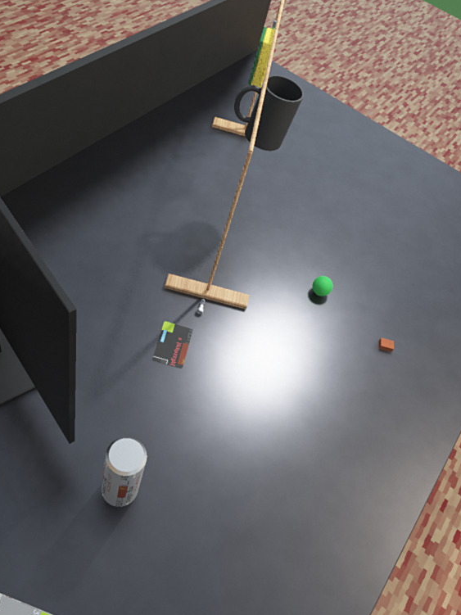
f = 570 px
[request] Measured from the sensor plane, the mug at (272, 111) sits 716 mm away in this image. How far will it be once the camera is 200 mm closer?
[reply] That comes to 516 mm.
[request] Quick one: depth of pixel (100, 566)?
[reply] The camera is 553 mm from pixel (100, 566).
